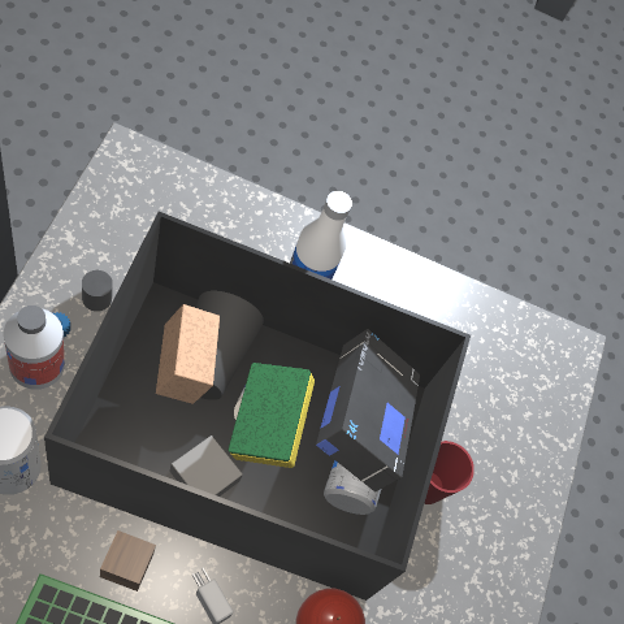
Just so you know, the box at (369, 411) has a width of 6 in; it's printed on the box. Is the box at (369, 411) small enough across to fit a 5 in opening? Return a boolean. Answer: False
